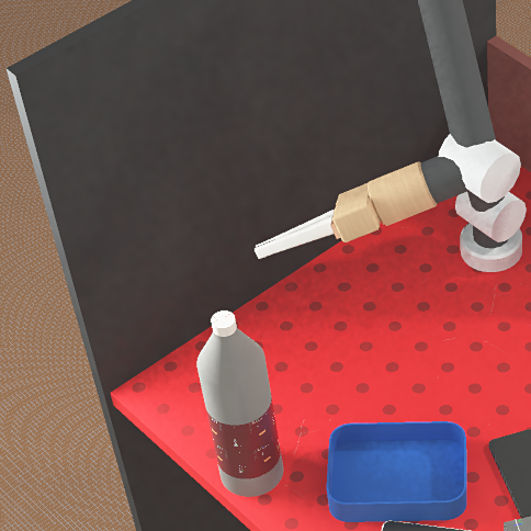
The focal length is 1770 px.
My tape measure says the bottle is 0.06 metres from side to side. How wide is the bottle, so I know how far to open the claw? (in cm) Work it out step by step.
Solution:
Actual span = 6.0 cm (given)
So the width is 6.0 cm.
